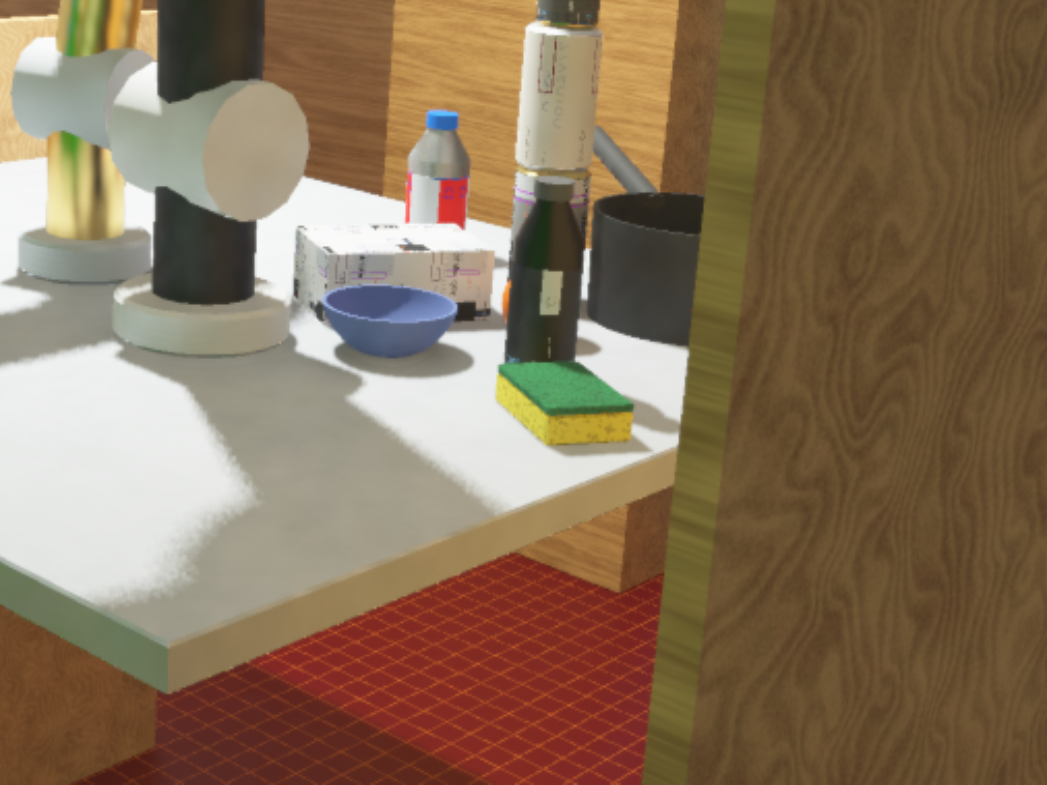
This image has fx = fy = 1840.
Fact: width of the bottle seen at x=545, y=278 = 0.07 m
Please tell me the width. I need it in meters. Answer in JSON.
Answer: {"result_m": 0.07}
